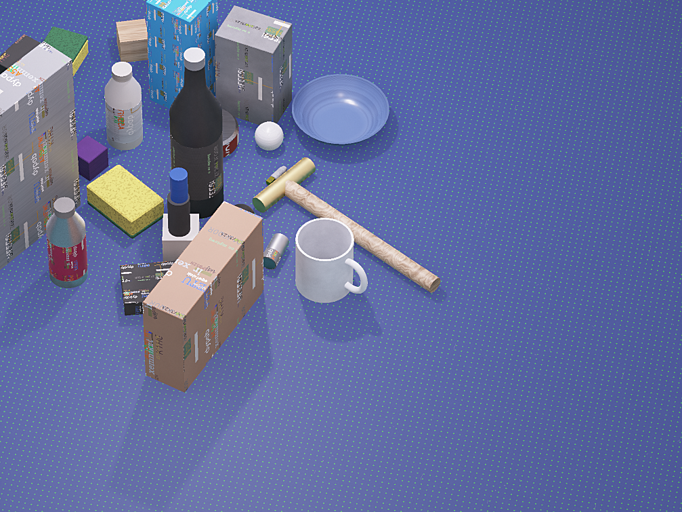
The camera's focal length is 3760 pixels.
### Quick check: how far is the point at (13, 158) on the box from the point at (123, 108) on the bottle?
0.9 feet

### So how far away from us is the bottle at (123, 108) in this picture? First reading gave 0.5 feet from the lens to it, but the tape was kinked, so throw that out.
18.2 feet

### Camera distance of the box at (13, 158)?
17.5 feet

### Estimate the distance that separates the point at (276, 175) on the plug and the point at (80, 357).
1.5 feet

